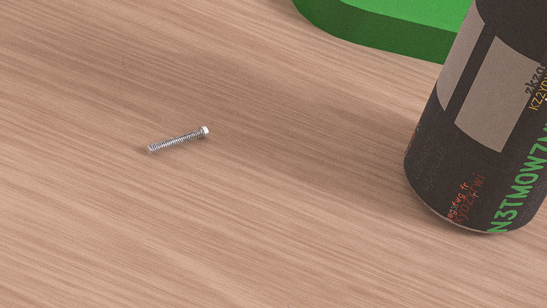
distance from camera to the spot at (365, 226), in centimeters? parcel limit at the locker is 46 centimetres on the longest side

Roughly 36.9 cm from the viewpoint.

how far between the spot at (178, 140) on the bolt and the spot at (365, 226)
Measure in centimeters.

7.3 cm or so.

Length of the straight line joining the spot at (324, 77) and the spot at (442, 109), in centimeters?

It's about 7.7 cm.

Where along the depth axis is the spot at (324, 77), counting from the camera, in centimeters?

I'd say 42.5 cm.

